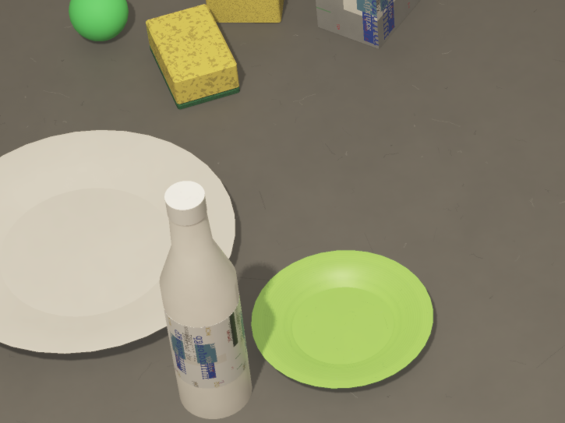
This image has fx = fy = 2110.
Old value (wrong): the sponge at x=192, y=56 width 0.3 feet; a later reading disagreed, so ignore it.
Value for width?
Around 0.2 feet.

